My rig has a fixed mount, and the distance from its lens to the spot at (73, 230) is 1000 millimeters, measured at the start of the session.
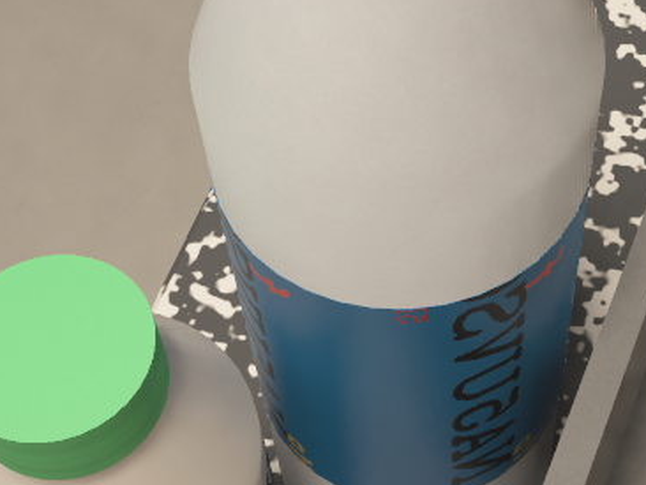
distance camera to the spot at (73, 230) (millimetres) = 1000
